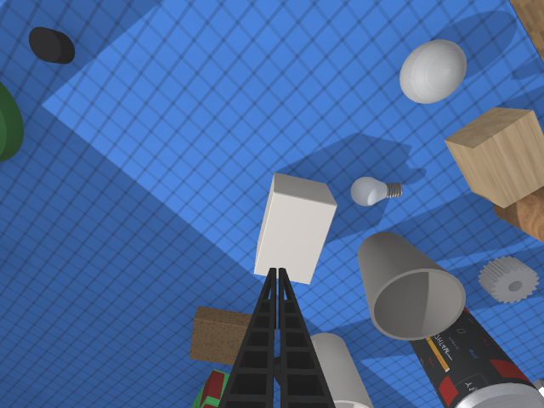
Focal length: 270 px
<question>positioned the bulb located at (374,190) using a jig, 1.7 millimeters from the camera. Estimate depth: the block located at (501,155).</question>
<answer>The depth is 206 millimeters.</answer>
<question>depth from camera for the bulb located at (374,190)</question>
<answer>I think there's been a mix-up: it looks like 233 millimeters, not 1.7 millimeters.</answer>
